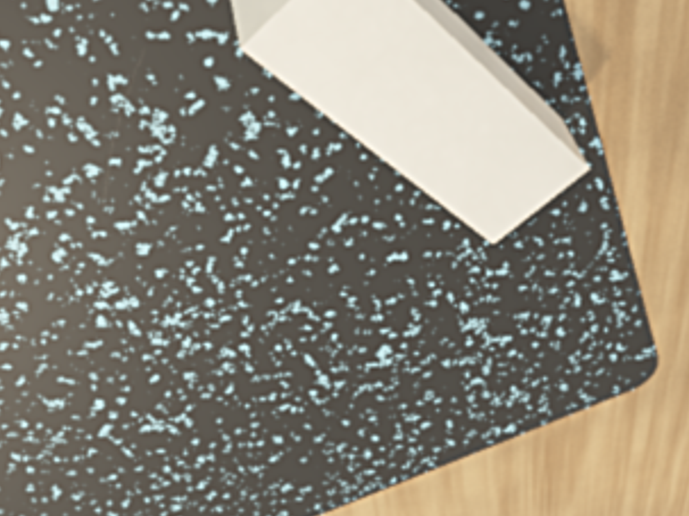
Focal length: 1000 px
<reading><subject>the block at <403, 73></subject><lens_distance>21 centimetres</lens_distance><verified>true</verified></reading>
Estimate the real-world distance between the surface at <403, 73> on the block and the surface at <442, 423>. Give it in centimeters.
15.4 centimetres.
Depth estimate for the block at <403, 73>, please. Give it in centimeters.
21 centimetres.
